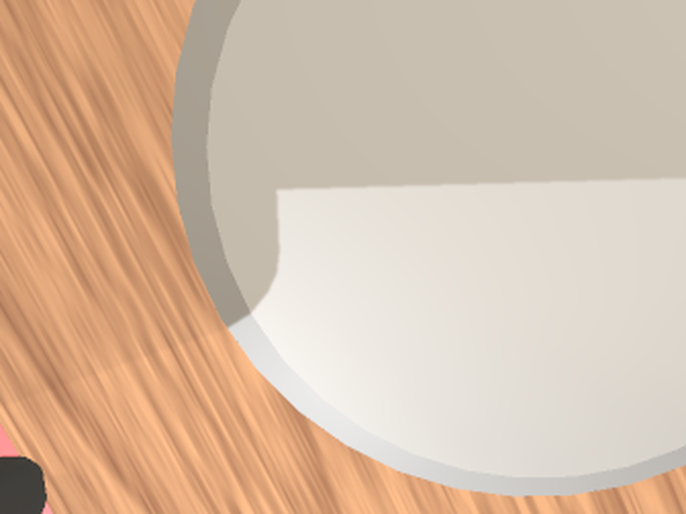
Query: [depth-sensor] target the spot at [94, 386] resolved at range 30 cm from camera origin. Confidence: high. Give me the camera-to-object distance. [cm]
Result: 30 centimetres
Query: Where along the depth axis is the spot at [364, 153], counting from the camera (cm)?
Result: 11.5 centimetres
